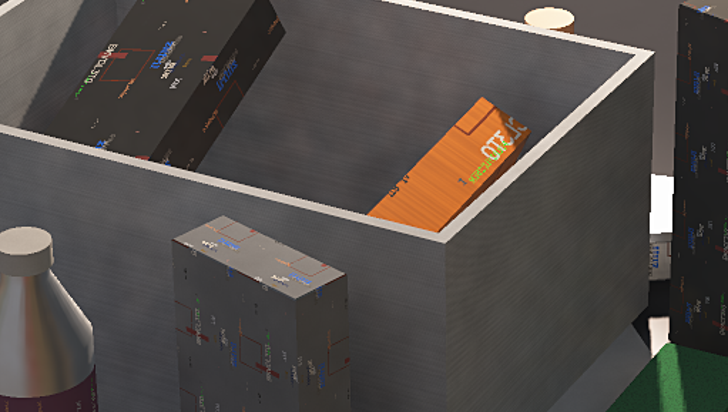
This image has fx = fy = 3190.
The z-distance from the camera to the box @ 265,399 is 1.64 metres.
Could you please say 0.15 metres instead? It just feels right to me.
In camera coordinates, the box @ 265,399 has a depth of 1.64 metres.
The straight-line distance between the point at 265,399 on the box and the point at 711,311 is 0.34 metres.
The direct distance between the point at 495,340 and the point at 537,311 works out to 0.05 metres.
